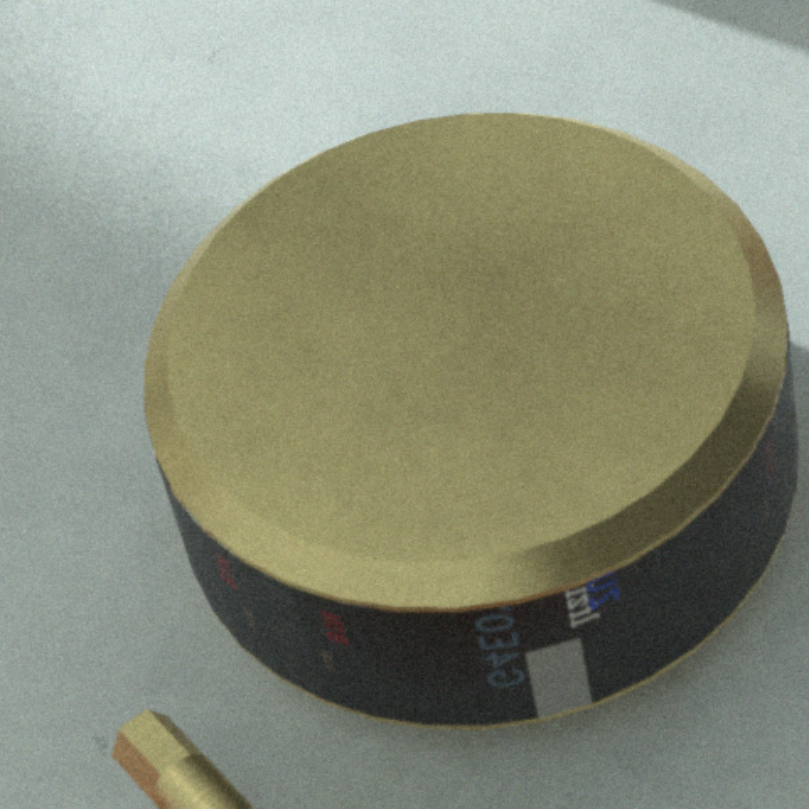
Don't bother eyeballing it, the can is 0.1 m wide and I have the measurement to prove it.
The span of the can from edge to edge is 0.1 m.
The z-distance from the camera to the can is 0.499 m.
